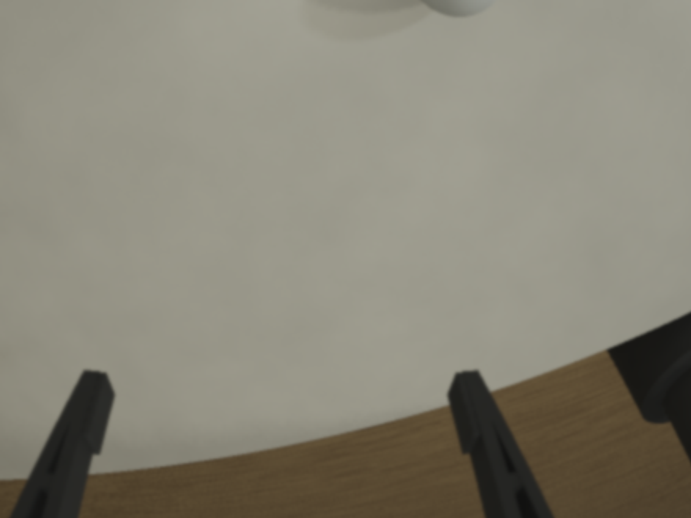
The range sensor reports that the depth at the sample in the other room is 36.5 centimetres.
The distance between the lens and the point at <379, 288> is 22.3 centimetres.
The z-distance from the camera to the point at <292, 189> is 18.9 centimetres.
